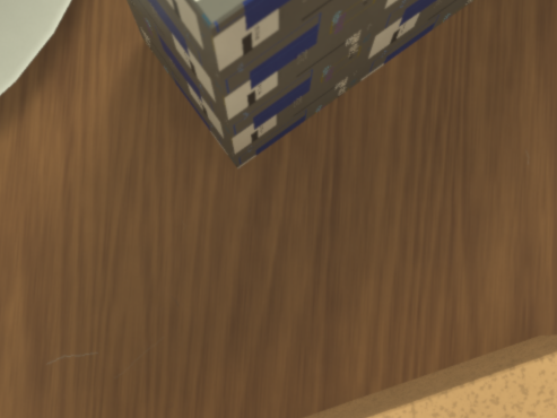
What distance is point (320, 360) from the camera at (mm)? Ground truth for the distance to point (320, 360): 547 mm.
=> 547
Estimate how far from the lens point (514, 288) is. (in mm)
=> 552
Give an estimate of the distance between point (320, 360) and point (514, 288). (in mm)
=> 100
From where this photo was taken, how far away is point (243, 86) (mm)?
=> 403
